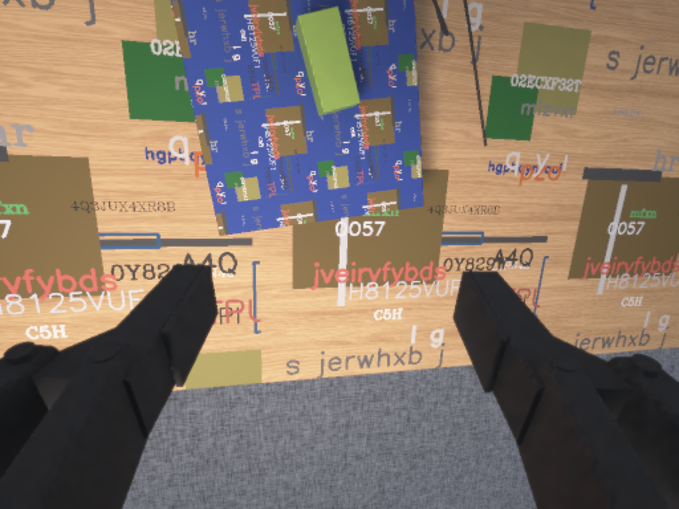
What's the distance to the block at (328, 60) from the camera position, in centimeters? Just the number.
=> 26
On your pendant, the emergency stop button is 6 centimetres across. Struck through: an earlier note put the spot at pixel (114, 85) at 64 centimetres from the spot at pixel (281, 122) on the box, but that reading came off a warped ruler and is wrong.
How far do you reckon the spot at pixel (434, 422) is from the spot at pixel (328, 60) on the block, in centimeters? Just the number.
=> 176
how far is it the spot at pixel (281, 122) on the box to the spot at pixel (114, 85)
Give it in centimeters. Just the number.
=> 16
